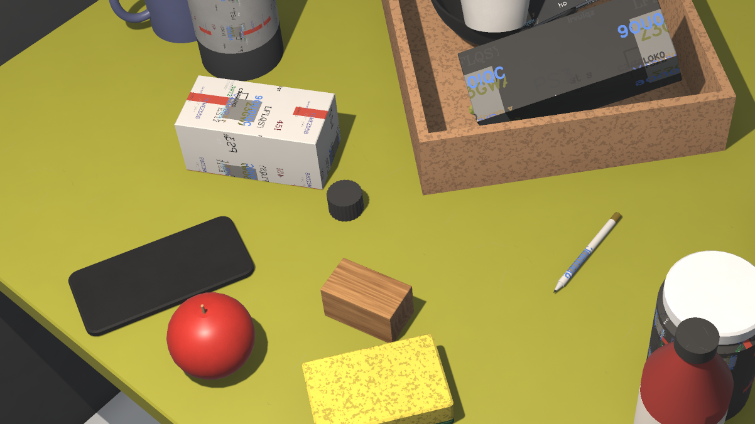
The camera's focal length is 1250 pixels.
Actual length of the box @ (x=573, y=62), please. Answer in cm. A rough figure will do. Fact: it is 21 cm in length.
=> 21
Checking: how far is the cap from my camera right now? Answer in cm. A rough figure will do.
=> 126
